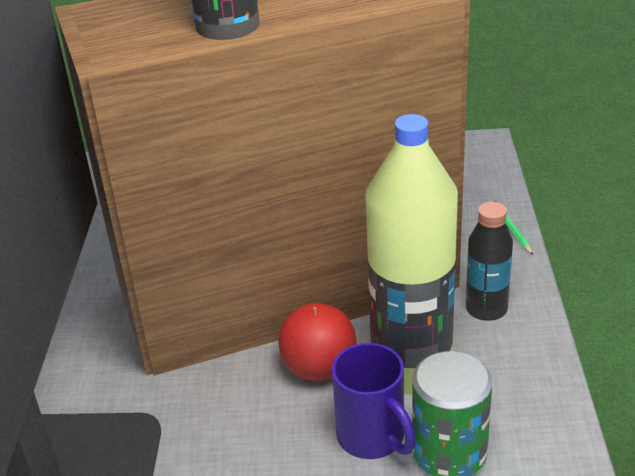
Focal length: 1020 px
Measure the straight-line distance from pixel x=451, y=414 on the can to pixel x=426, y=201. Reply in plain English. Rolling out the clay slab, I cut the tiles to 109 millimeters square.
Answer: Roughly 196 millimeters.
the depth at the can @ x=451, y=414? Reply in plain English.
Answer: 926 millimeters or so.
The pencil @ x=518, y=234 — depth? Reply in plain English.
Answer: It's 1273 millimeters away.
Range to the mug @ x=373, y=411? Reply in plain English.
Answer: Somewhere near 973 millimeters.
